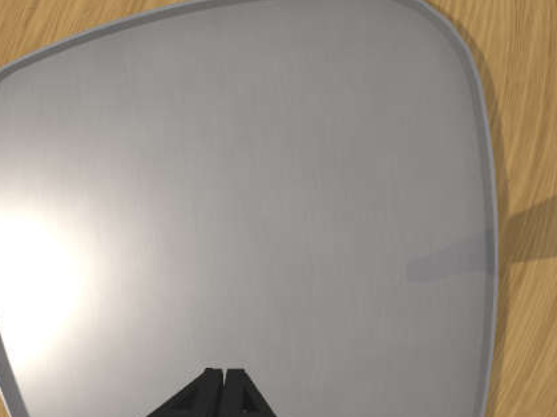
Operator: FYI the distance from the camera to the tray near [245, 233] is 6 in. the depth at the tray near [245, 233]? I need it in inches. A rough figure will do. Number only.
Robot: 6
